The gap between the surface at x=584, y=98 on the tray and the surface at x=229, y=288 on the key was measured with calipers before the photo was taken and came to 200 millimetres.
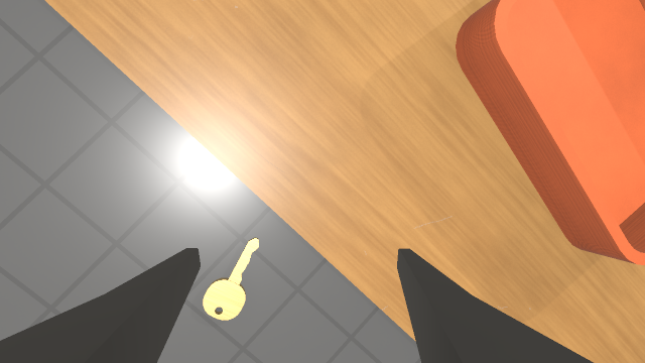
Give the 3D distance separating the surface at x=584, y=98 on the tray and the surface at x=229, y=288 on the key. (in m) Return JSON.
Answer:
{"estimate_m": 0.2}
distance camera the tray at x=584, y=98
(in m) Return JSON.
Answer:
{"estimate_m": 0.178}
